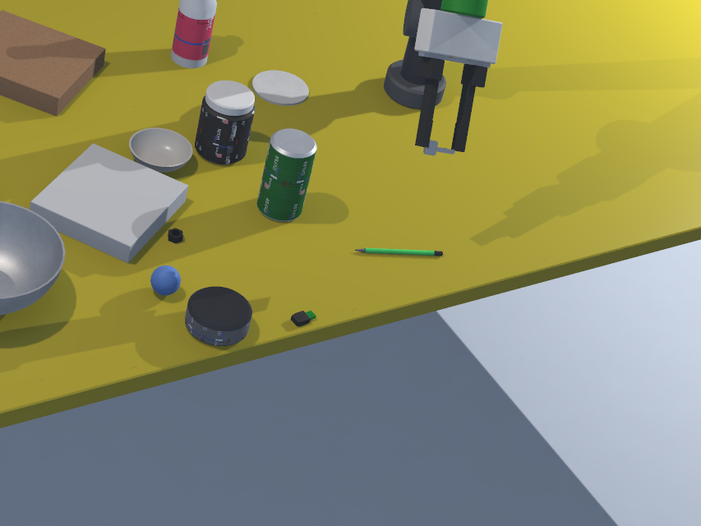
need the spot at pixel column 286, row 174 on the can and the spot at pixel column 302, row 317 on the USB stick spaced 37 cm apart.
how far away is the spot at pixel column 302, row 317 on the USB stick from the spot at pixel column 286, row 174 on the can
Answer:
22 cm
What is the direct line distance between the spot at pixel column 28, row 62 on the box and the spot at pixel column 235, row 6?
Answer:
44 cm
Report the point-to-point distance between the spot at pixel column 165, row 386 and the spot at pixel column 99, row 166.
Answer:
75 cm
